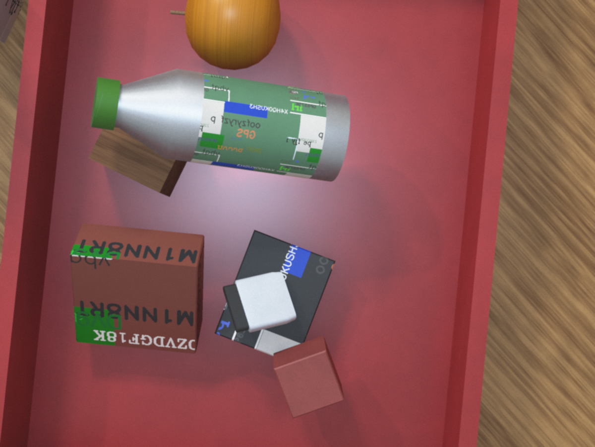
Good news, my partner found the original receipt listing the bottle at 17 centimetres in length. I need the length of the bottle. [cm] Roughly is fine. 17 centimetres.
